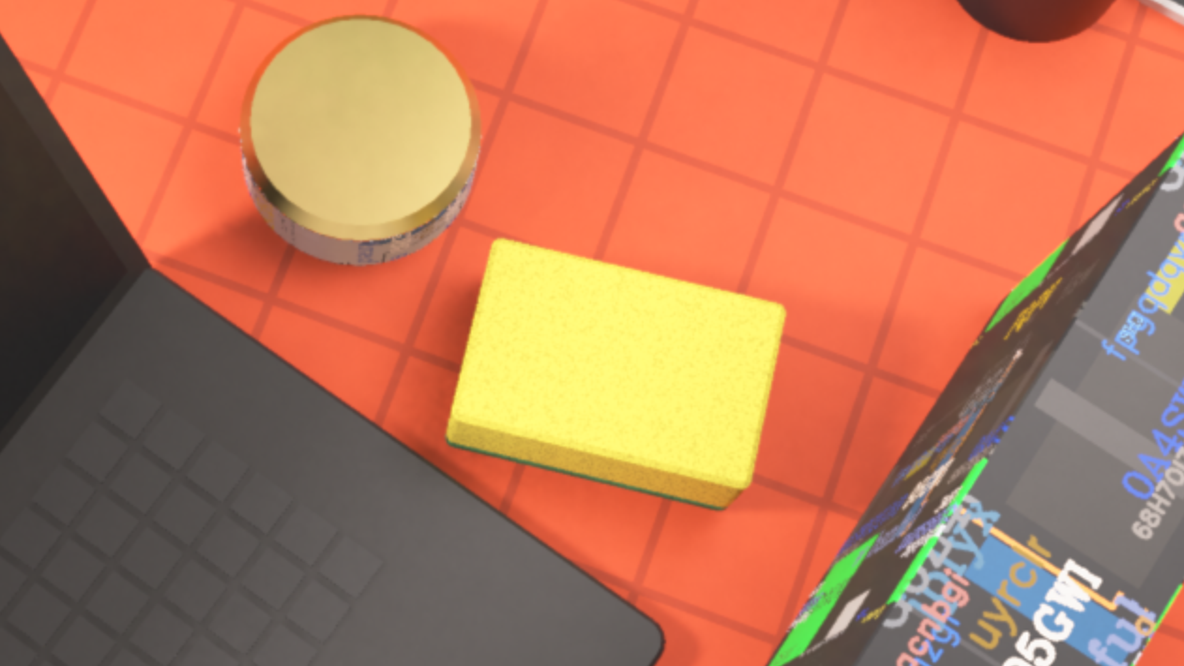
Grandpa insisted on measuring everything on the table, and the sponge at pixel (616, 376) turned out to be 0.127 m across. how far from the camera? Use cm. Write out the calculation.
True size ≈ 12.7 cm, as given
Opposite edges: (469, 342), (763, 411)
Size in the image = √((763 - 469)² + (411 - 342)²) = 302 px
Focal length ≈ 1950 px
Distance from the camera = focal length · true size / size in the image = 1950 · 12.7 / 302 = 82.0 cm
